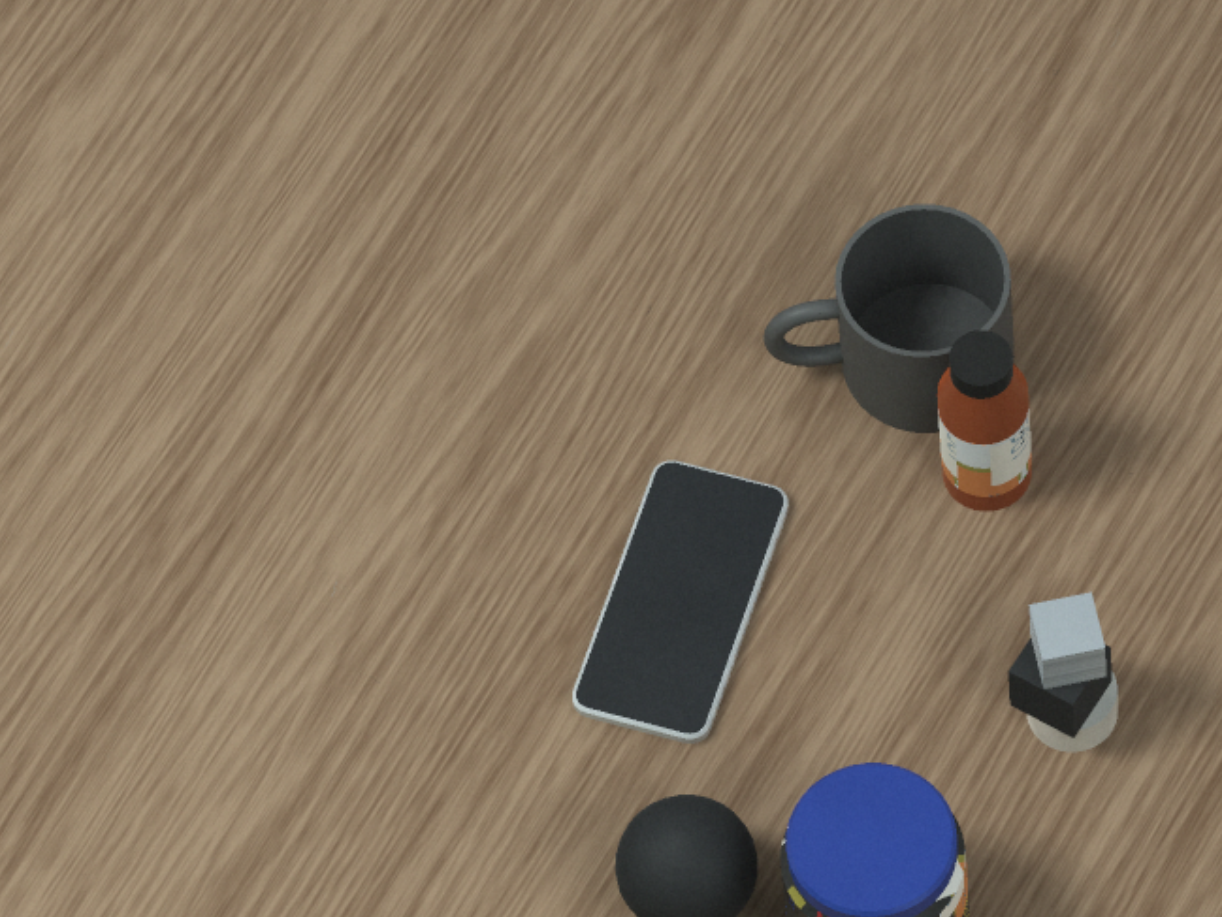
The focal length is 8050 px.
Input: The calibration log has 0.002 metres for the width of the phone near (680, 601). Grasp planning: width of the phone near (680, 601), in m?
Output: That 0.002 metres doesn't fit this picture. I'd estimate 0.07 metres.
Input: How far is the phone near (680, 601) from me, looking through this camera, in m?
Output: 3.86 metres
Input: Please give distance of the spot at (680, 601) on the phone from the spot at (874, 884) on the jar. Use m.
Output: 0.23 metres
